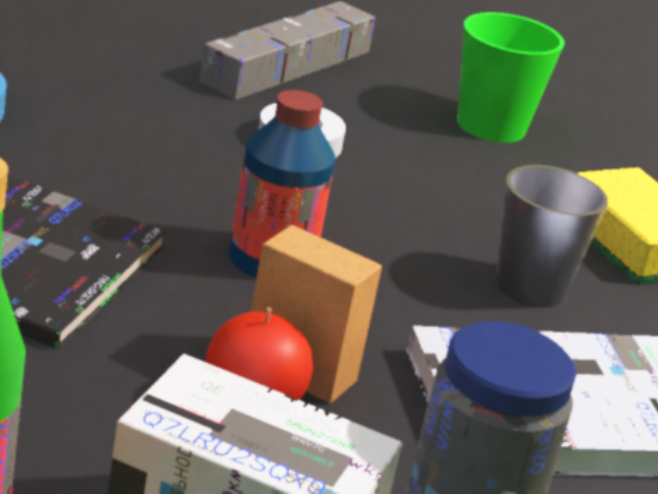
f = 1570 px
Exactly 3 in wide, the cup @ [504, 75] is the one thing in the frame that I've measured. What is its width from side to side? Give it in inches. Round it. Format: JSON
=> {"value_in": 3}
